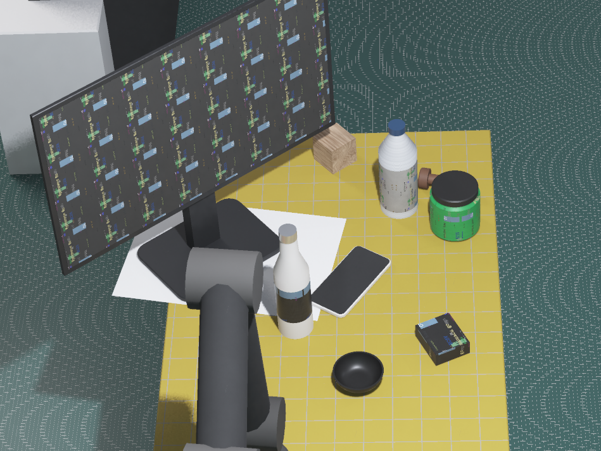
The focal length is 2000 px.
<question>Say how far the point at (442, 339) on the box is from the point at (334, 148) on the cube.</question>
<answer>Just about 0.48 m.</answer>
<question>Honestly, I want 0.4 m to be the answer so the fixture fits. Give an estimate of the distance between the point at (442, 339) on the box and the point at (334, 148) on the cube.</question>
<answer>0.48 m or so.</answer>
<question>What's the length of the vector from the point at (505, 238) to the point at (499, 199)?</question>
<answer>Straight line: 0.12 m.</answer>
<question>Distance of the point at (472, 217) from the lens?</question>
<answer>Maybe 3.49 m.</answer>
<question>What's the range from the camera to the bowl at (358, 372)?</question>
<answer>About 3.32 m from the camera.</answer>
